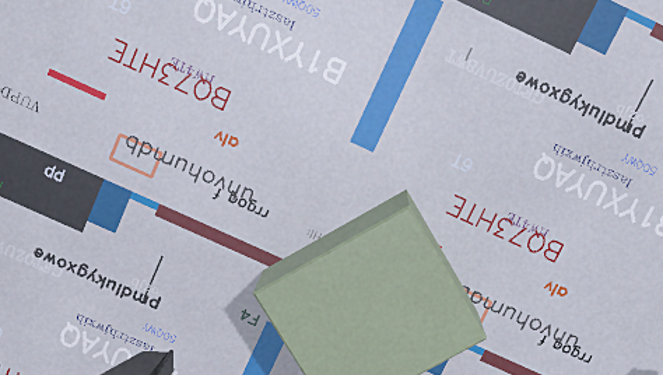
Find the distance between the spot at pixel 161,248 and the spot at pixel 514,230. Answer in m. 0.073
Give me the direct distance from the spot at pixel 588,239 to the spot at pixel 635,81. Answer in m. 0.033
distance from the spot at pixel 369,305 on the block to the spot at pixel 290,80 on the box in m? 0.047
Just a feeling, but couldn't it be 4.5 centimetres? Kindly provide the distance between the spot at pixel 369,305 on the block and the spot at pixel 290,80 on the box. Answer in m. 0.047
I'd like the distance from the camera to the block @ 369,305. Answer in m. 0.16
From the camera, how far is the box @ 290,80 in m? 0.169
